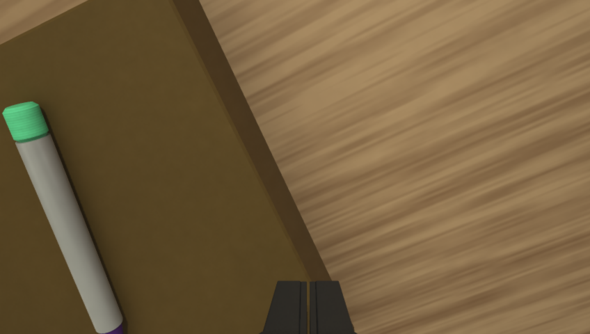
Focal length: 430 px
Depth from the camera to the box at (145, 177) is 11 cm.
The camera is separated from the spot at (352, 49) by 12 cm.
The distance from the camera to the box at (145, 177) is 11 cm.
